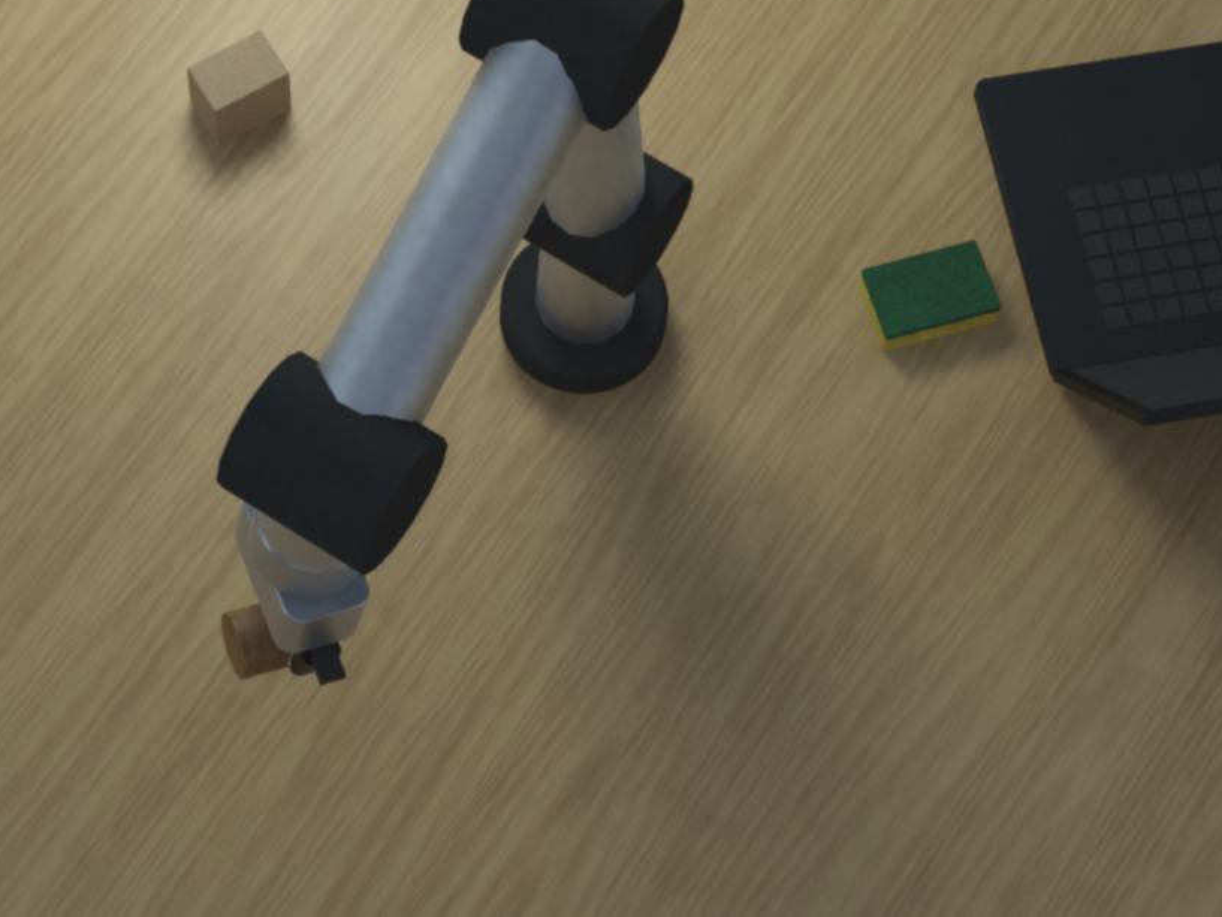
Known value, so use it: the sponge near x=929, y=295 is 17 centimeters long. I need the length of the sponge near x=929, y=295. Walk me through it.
True size = 17.0 cm, as given
There's nothing to calculate: the length is 17.0 cm.
